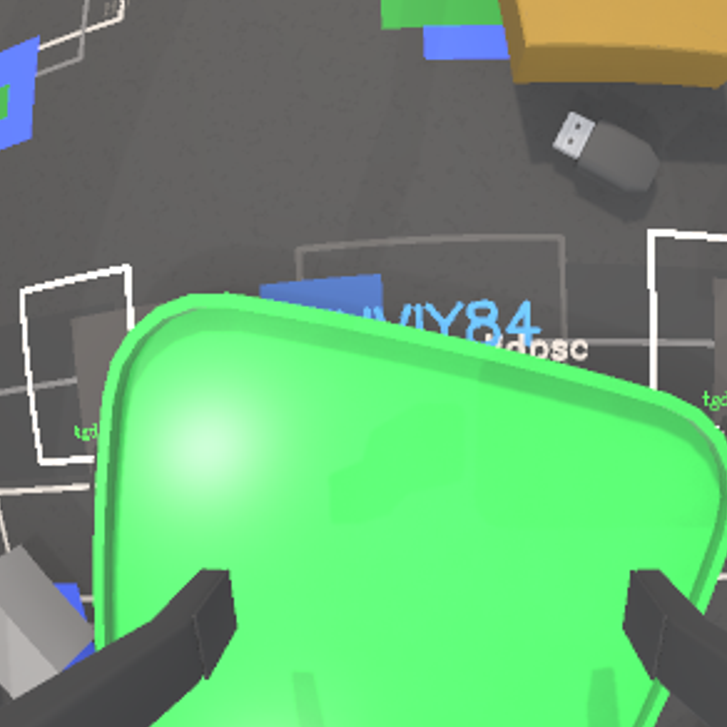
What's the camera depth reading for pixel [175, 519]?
20.5 cm.
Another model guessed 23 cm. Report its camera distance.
20.5 cm.
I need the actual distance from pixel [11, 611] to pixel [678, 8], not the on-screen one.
31.1 cm.
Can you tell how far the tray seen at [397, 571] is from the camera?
19.7 cm.
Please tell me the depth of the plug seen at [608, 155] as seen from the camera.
17.4 cm.
